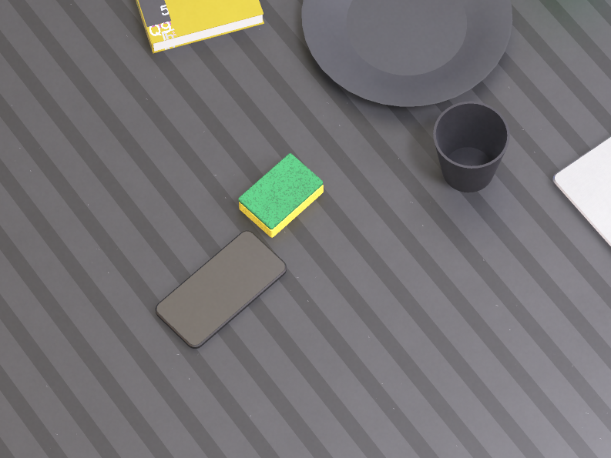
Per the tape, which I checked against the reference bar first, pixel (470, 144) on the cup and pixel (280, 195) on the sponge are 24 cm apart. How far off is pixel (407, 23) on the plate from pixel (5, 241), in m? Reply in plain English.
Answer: Measured in 3D, the distance from pixel (407, 23) on the plate to pixel (5, 241) is 0.56 metres.
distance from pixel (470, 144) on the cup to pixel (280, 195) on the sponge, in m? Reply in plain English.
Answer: The vector from pixel (470, 144) on the cup to pixel (280, 195) on the sponge has a length of 0.24 metres.
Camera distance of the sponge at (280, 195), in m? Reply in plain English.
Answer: Relative to the camera, the sponge at (280, 195) sits at a depth of 2.86 metres.
